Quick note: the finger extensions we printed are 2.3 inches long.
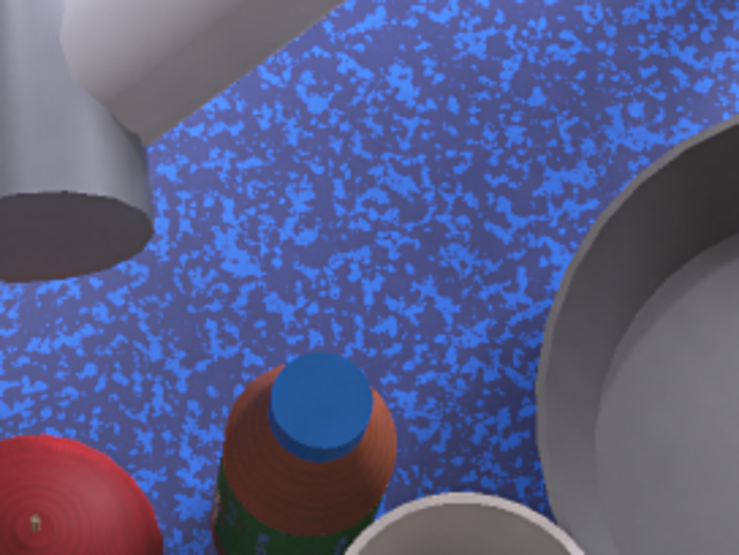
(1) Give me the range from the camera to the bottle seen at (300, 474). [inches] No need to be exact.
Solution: Roughly 32 inches.
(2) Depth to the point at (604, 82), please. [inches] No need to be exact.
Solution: Roughly 39 inches.
